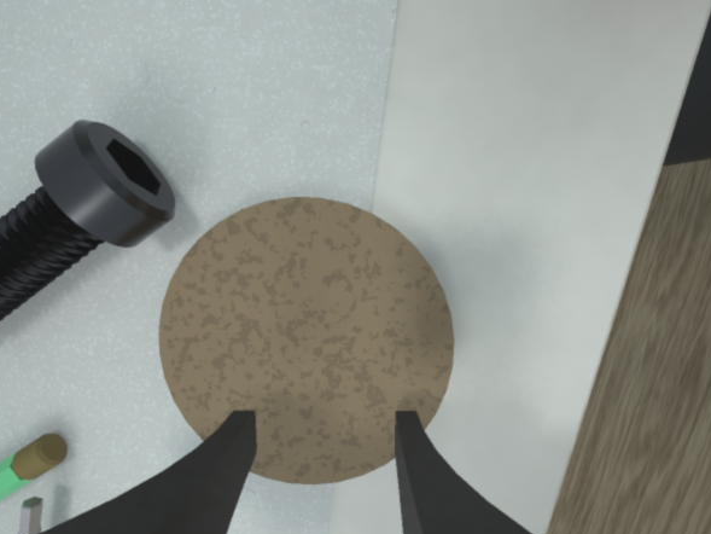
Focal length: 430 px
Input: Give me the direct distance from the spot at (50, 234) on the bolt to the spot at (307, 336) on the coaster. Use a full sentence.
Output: The vector from the spot at (50, 234) on the bolt to the spot at (307, 336) on the coaster has a length of 7 cm.
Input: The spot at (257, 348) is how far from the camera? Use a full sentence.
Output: The z-distance from the camera to the spot at (257, 348) is 12.7 cm.
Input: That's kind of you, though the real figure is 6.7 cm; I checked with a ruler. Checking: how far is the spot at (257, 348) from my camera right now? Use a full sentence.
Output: The distance between the lens and the spot at (257, 348) is 6.7 cm.
